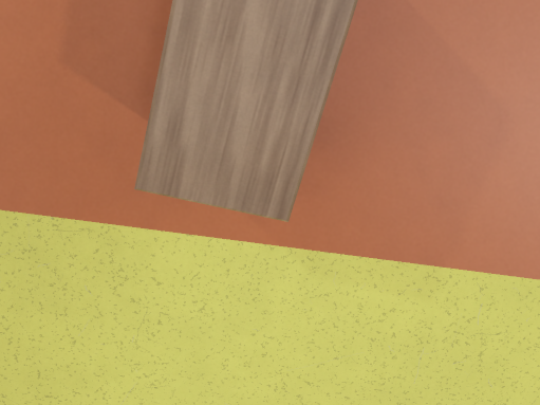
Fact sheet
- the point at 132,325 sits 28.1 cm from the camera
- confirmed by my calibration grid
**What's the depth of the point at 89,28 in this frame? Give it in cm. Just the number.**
22.9

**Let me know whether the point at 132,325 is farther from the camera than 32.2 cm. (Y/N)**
N

